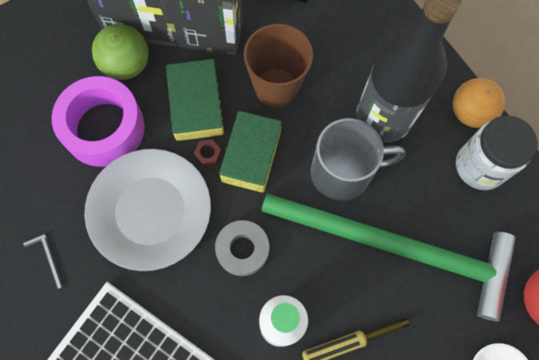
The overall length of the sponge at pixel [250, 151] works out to 98 millimeters.
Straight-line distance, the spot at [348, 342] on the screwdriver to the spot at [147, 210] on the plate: 311 millimeters.
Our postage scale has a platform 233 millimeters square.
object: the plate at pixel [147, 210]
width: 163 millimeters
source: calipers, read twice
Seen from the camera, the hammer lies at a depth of 714 millimeters.
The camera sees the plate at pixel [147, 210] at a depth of 747 millimeters.
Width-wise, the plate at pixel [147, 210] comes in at 163 millimeters.
